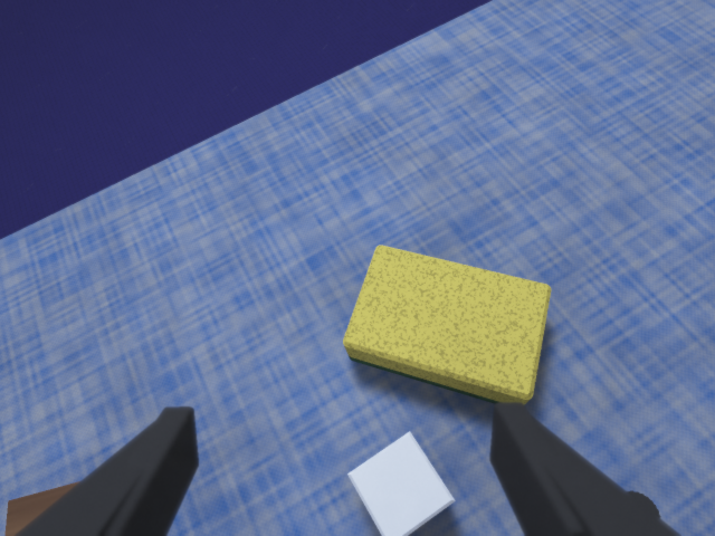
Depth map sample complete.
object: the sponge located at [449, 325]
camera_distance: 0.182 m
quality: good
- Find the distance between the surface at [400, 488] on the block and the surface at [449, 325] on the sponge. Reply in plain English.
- I get 0.061 m.
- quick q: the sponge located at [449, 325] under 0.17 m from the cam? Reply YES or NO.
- NO
